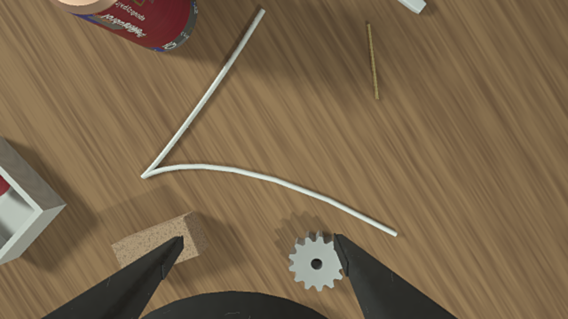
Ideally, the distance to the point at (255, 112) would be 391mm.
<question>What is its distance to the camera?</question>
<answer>About 308mm from the camera.</answer>
